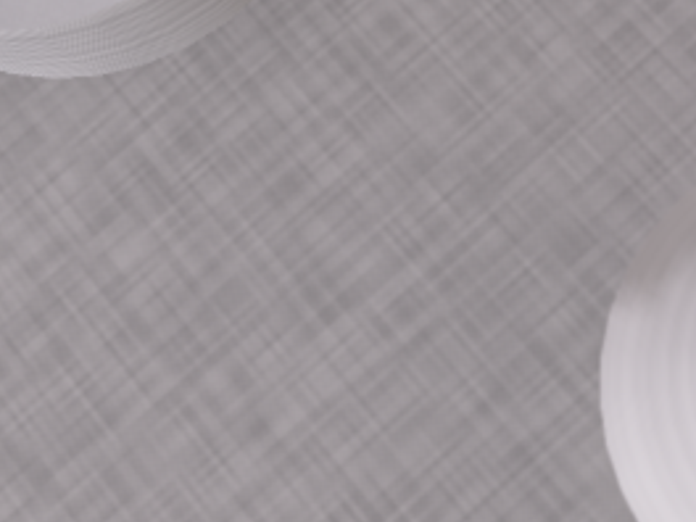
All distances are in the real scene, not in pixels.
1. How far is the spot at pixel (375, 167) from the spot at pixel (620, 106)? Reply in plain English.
About 1.6 in.
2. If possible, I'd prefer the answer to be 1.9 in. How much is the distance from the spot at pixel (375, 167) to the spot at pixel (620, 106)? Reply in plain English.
Around 1.6 in, point to point.
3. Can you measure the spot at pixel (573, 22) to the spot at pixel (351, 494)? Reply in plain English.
It's about 3.3 in.
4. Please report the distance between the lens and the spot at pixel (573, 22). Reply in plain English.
Close to 8.7 in.
